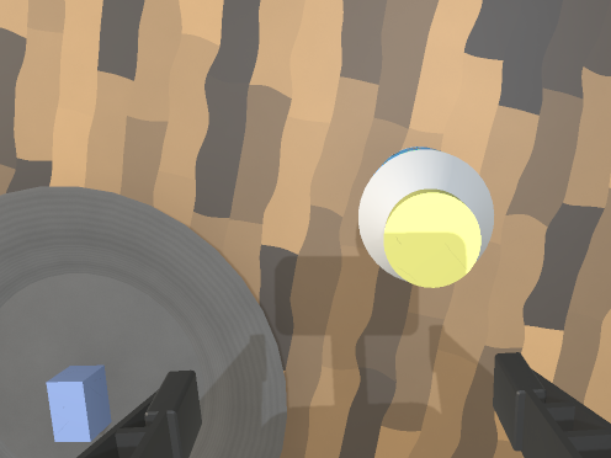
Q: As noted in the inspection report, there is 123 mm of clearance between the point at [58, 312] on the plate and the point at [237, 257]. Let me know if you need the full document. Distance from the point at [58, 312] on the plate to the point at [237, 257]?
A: 123 mm
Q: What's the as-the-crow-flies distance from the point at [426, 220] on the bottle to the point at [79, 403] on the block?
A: 275 mm
